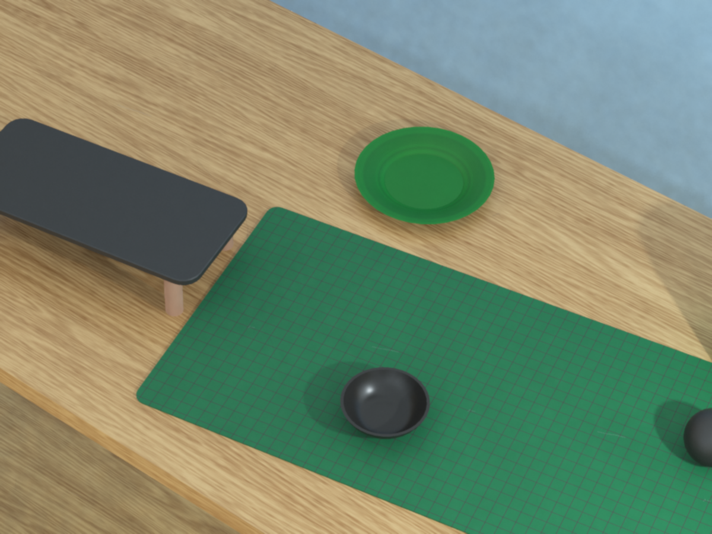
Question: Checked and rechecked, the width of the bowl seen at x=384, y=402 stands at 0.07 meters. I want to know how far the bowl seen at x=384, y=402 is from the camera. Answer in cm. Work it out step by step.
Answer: Real size = 7.0 cm, as given
Opposite edges: (340, 403), (429, 403)
Size in the image = 429 − 340 = 89 px
Focal length ≈ 1990 px
Depth = focal length × real size ÷ size in the image = 1990 × 7.0 ÷ 89 = 156.5 cm
